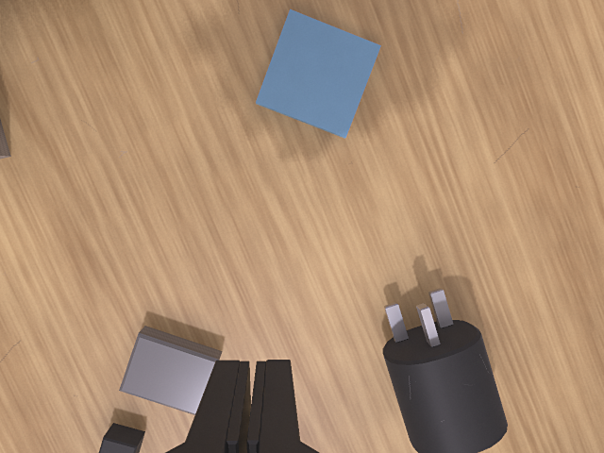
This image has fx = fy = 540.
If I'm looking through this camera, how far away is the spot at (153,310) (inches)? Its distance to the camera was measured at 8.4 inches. 8.4 inches
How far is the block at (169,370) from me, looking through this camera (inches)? ~8 inches
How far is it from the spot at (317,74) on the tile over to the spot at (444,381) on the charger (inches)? ~4.7 inches
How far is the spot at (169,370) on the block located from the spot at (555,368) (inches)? ~6.1 inches
